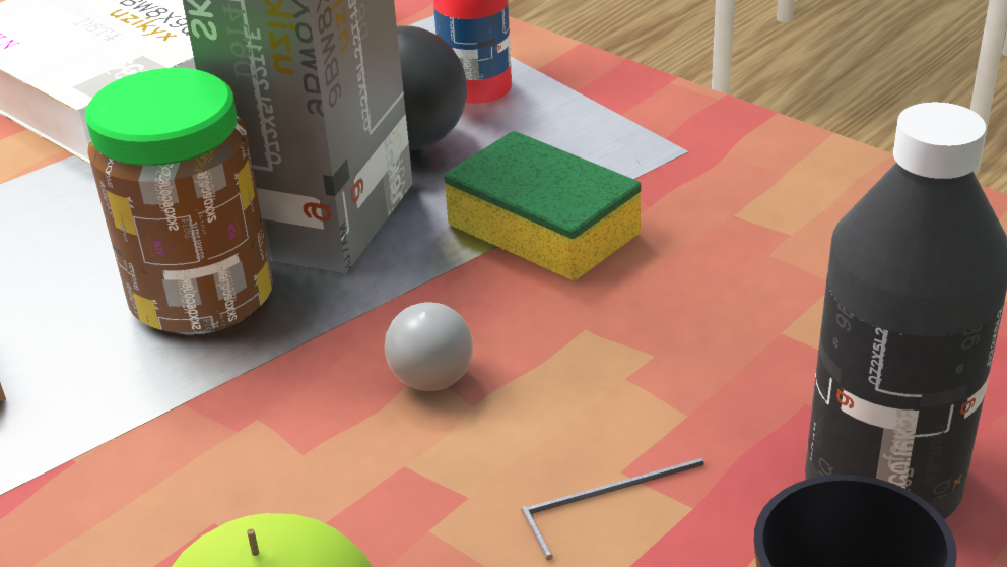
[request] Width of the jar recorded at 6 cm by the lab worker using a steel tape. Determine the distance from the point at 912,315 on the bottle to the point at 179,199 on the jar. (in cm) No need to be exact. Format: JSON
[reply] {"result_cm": 29}
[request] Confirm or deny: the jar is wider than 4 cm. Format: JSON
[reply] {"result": true}
